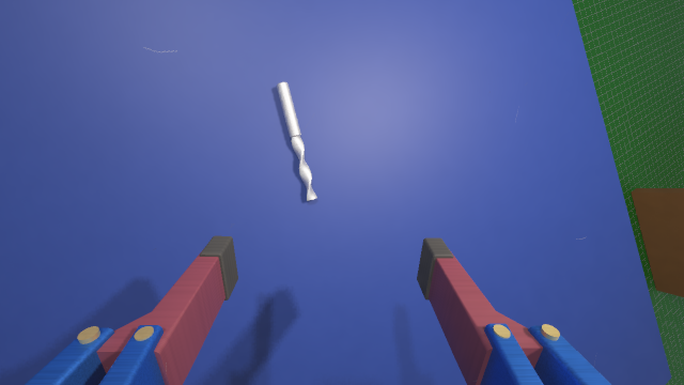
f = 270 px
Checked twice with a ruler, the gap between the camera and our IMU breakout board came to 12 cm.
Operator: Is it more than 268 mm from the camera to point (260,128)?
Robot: No
